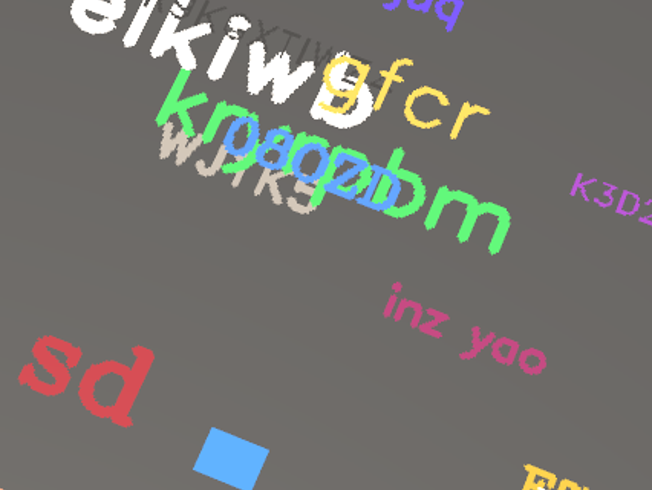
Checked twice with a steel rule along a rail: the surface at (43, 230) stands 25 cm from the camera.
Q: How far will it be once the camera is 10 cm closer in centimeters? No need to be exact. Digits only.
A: 15
